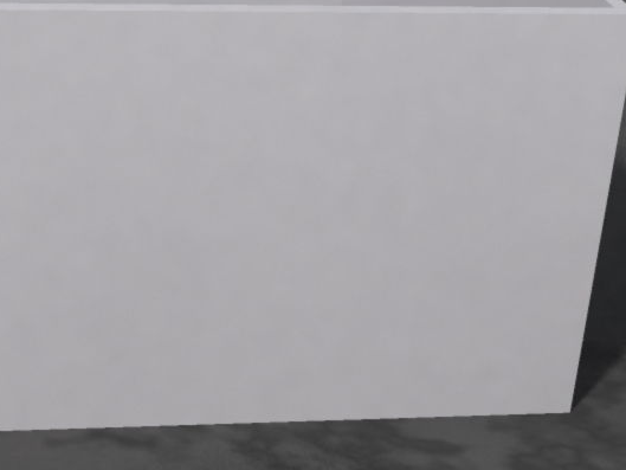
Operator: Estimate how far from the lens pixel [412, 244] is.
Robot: Measured from the camera, pixel [412, 244] is 55.2cm away.
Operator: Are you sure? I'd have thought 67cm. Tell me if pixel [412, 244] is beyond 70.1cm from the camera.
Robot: No
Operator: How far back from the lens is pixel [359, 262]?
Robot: The z-distance from the camera to pixel [359, 262] is 55cm.
